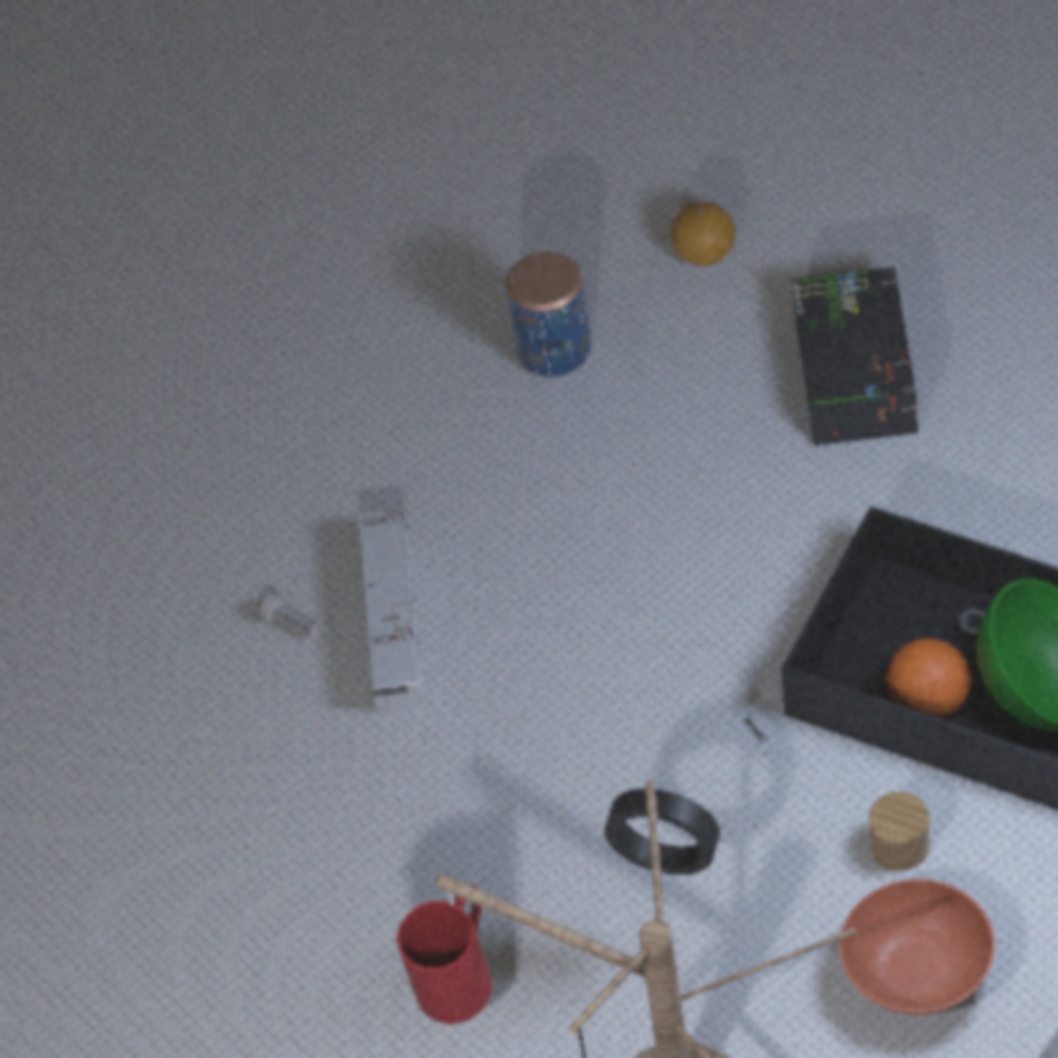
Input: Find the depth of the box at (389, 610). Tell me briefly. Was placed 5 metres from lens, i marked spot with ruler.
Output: 5 metres from the camera.
